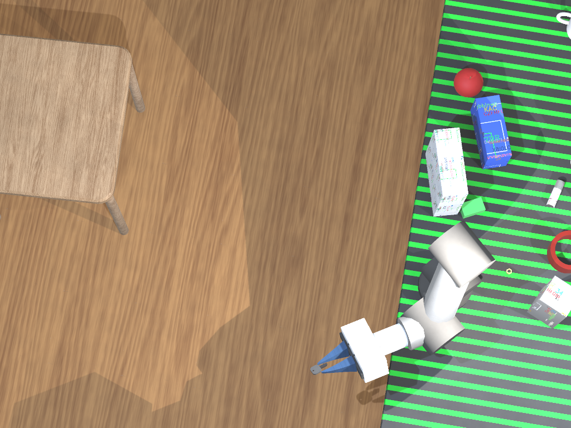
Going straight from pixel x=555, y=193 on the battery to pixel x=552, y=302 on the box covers 35 cm.
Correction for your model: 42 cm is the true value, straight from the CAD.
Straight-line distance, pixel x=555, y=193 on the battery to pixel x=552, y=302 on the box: 42 cm.
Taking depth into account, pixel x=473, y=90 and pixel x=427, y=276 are 64 cm apart.
